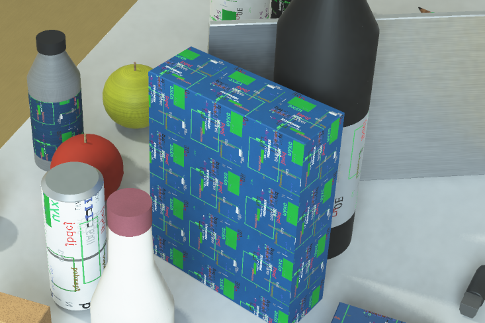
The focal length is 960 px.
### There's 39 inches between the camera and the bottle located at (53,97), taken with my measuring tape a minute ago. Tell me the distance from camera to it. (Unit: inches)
39 inches

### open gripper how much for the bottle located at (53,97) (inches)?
2.1 inches

